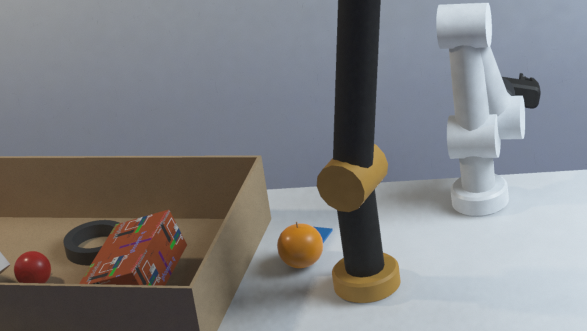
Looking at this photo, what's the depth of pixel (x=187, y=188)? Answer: approximately 307 centimetres
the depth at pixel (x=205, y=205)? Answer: approximately 308 centimetres
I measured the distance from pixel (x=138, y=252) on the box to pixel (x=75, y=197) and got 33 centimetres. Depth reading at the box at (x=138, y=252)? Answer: approximately 280 centimetres
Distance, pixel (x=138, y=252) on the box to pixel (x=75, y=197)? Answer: 33 centimetres
